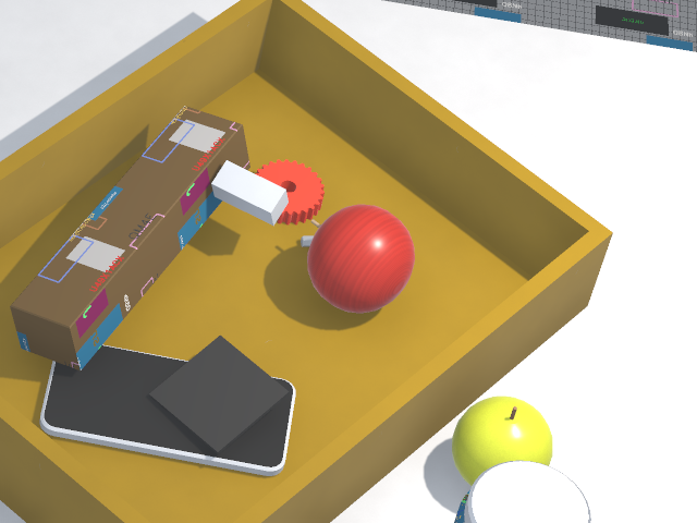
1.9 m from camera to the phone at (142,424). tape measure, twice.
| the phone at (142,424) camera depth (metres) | 1.9 |
